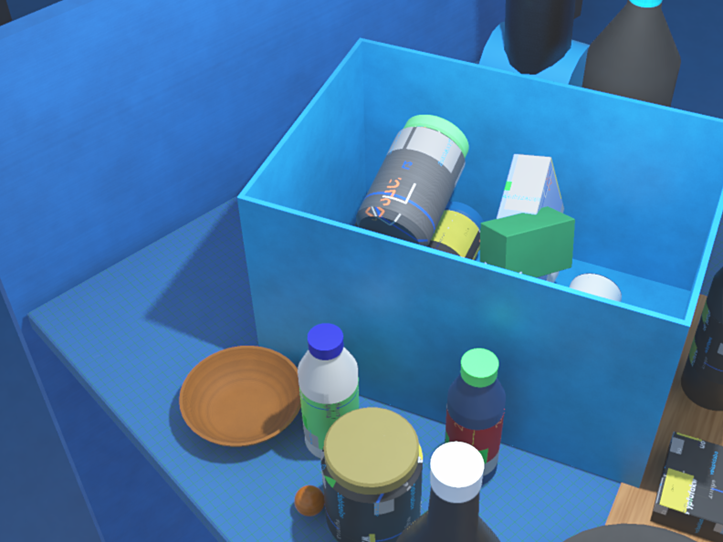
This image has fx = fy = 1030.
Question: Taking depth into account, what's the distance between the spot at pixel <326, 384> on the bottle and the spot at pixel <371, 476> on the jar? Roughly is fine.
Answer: The segment joining the spot at pixel <326, 384> on the bottle and the spot at pixel <371, 476> on the jar has a length of 10 cm.

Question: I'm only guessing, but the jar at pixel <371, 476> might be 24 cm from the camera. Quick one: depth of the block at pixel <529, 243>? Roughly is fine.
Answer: The block at pixel <529, 243> sits 89 cm from the camera.

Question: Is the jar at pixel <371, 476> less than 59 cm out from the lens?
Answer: nope

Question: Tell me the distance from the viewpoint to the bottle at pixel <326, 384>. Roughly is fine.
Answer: The distance between the lens and the bottle at pixel <326, 384> is 87 cm.

